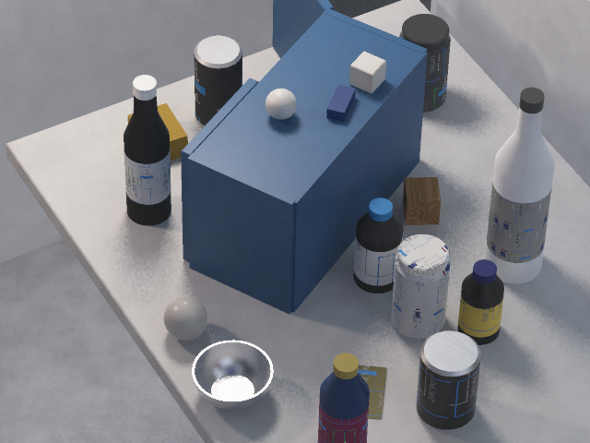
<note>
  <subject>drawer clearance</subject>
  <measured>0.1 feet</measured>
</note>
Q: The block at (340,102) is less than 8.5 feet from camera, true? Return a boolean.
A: False
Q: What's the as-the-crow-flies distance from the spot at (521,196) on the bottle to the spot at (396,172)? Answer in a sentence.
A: The segment joining the spot at (521,196) on the bottle and the spot at (396,172) has a length of 0.9 feet.
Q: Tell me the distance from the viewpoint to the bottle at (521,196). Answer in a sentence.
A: The distance from the camera to the bottle at (521,196) is 10.3 feet.
